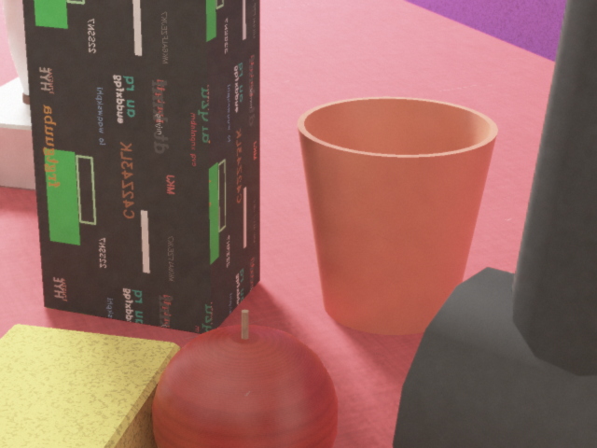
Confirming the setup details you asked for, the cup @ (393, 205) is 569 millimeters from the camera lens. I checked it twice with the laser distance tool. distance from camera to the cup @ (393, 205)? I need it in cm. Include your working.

Depth: about 56.9 cm, as given
Answer: 56.9 cm
